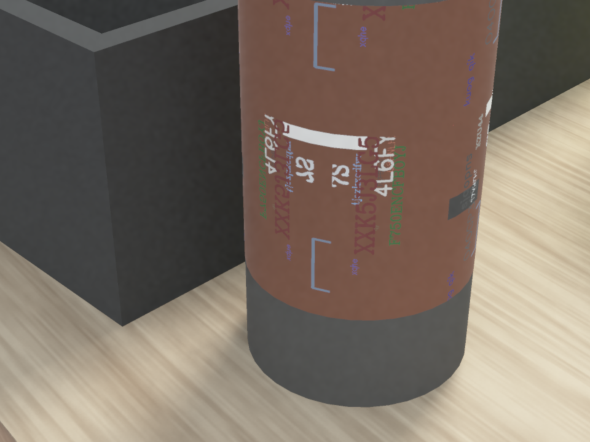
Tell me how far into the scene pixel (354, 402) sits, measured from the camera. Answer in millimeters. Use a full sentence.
Relative to the camera, pixel (354, 402) sits at a depth of 395 millimeters.
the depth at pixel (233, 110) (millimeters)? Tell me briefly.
The camera depth at pixel (233, 110) is 437 millimeters.
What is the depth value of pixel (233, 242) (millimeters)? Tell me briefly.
The depth of pixel (233, 242) is 468 millimeters.
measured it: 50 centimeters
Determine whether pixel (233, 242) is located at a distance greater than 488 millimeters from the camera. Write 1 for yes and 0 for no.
1
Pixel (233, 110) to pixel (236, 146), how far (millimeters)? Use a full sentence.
A string stretched from pixel (233, 110) to pixel (236, 146) would measure 18 millimeters.
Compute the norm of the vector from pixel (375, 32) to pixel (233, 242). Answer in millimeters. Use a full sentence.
The direct distance between pixel (375, 32) and pixel (233, 242) works out to 182 millimeters.
